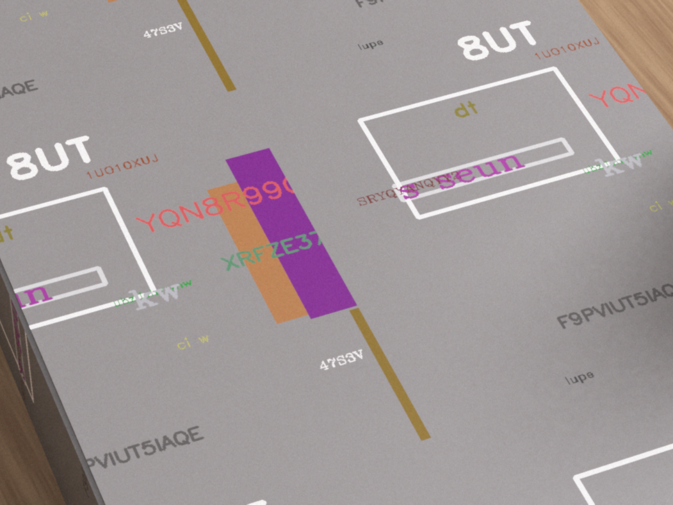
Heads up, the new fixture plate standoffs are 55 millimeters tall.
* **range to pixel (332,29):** 532 millimeters.
